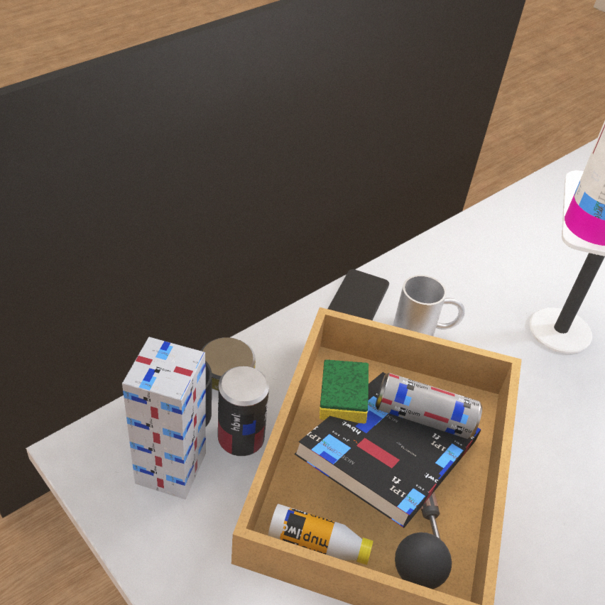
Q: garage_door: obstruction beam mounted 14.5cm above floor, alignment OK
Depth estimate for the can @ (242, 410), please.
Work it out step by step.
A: Physical size ≈ 6.3 cm
Endpoints: (218, 411), (266, 411)
Size in the image = 266 - 218 = 48 px
Focal length ≈ 770 px
Distance = focal length · physical size / size in the image = 770 · 6.3 / 48 = 101.1 cm
